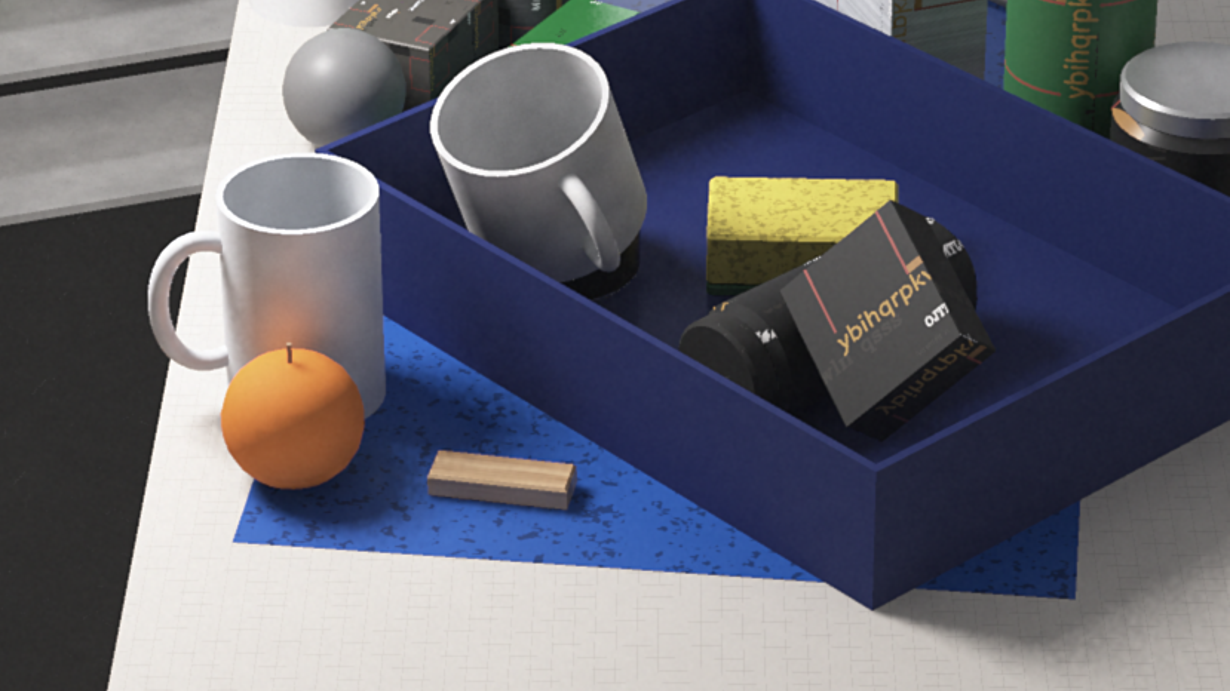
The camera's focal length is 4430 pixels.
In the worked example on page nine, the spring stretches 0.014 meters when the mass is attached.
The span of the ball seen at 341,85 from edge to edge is 0.06 meters.
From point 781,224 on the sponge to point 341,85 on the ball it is 0.26 meters.
